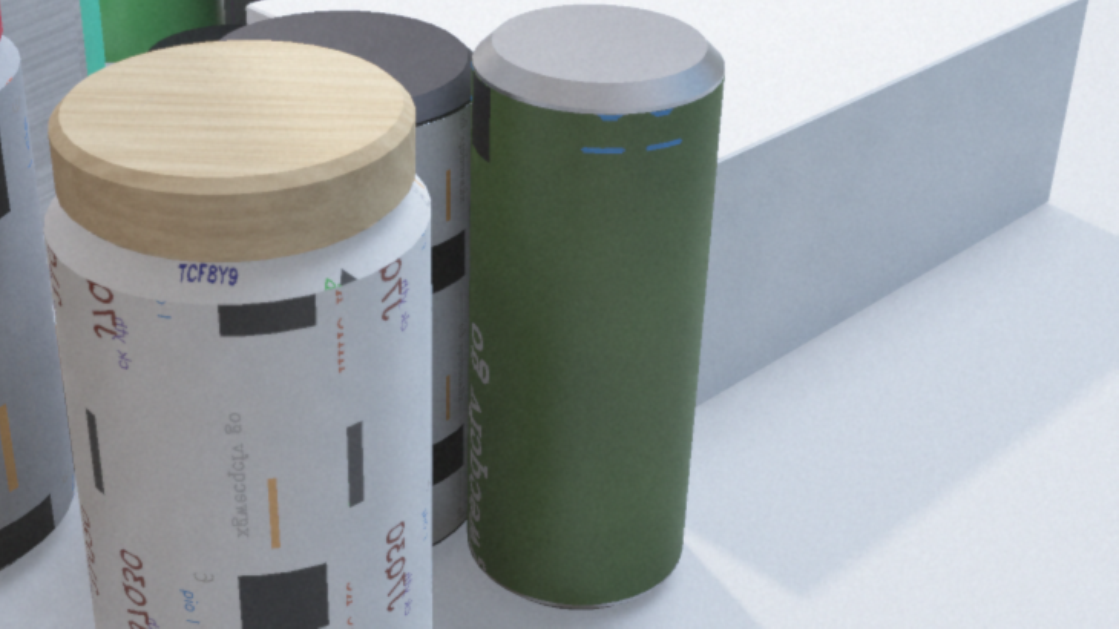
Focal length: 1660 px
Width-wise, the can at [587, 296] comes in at 51 millimetres.
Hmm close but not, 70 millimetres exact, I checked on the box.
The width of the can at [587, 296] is 70 millimetres.
